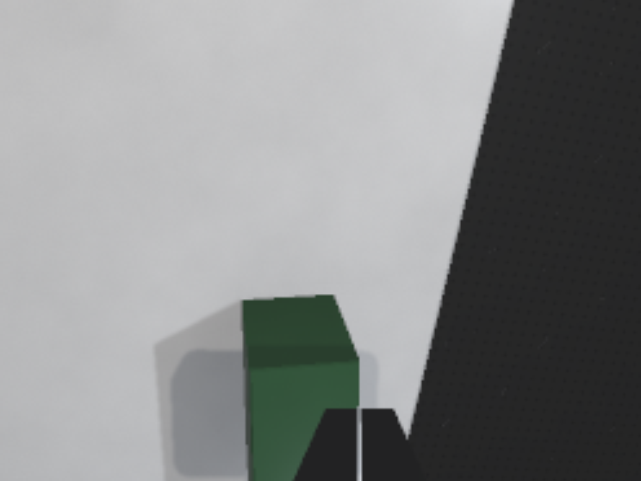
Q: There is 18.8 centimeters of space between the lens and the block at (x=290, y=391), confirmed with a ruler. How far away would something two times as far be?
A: 37.6 centimeters
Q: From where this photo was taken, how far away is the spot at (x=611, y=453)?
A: approximately 108.8 centimeters
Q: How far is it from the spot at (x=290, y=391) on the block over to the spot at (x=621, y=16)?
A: approximately 81.6 centimeters
